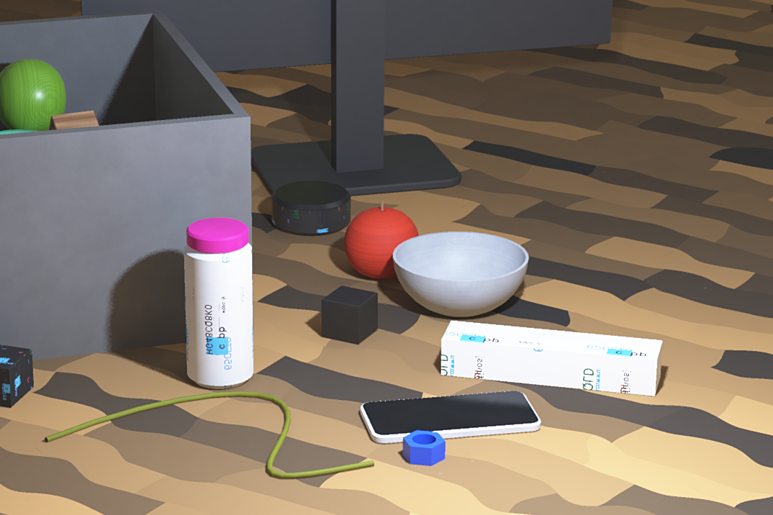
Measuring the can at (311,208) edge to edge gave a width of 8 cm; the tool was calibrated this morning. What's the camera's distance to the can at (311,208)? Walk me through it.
True size = 8.0 cm (as stated)
Opposite edges: (271, 208), (350, 208)
Size in pixels = 350 - 271 = 79 px
Focal length ≈ 2380 px
Depth = focal length × true size / size in pixels = 2380 × 8.0 / 79 = 241.0 cm
